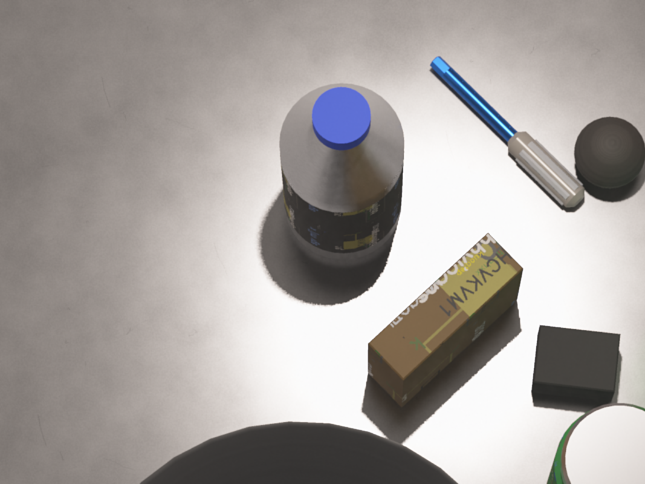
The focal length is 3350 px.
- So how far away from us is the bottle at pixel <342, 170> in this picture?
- 5.7 feet
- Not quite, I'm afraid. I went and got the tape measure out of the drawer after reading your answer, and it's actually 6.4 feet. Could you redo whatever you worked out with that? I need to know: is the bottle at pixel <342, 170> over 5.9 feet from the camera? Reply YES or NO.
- YES
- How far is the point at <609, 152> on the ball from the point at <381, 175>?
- 0.6 feet
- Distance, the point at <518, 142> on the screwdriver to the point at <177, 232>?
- 0.7 feet
